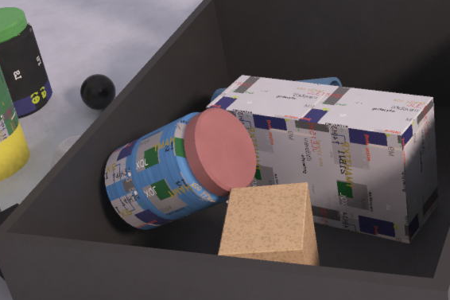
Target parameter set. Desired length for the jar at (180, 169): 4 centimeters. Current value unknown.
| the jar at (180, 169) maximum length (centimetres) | 12 |
